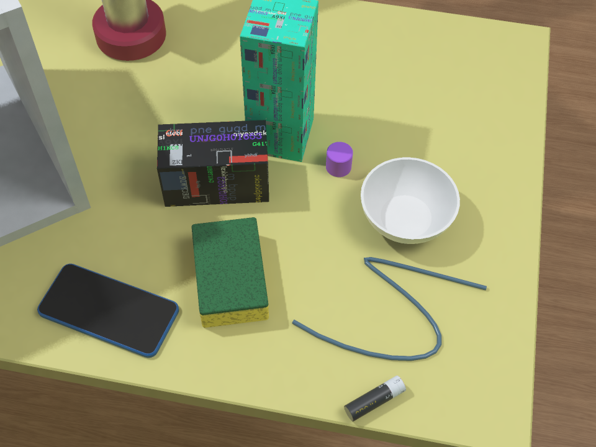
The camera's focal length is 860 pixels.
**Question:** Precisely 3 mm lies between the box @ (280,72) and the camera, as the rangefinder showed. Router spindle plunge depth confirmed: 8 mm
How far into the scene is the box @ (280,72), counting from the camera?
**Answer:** About 933 mm, going by the photo. Is 3 mm a typo?

